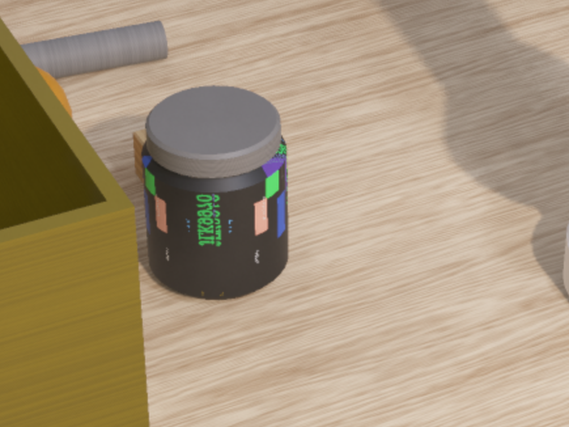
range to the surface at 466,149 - 116.8 centimetres
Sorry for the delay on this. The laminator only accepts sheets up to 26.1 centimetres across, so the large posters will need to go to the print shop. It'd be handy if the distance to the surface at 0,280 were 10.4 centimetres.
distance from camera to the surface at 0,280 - 73.3 centimetres
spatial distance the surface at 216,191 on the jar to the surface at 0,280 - 28.3 centimetres
